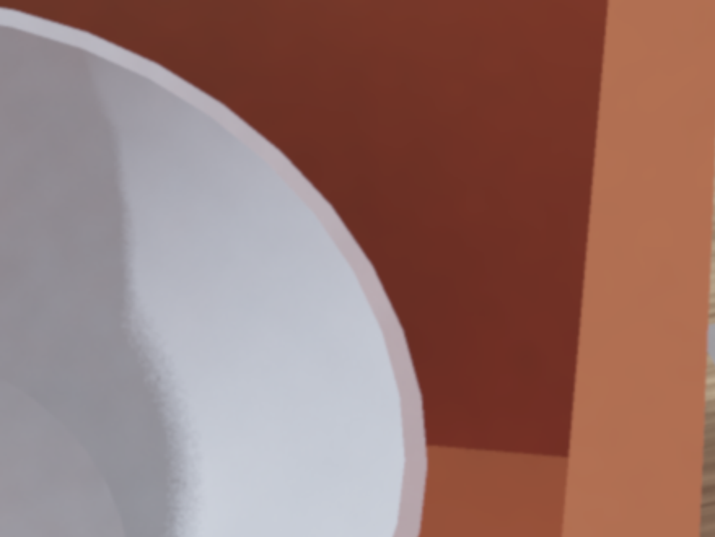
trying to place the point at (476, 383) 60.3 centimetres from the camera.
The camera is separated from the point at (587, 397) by 31.6 centimetres.
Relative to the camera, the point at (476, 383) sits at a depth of 53.4 centimetres.
